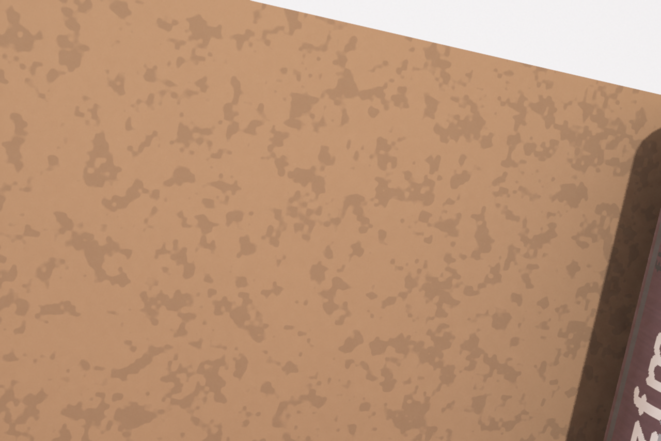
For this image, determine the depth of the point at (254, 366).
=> 0.202 m.
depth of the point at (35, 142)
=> 0.181 m.
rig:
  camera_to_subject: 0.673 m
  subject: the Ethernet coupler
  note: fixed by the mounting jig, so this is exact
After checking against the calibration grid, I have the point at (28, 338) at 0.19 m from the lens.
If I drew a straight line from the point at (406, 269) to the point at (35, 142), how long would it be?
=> 0.081 m.
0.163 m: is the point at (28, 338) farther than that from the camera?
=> Yes.
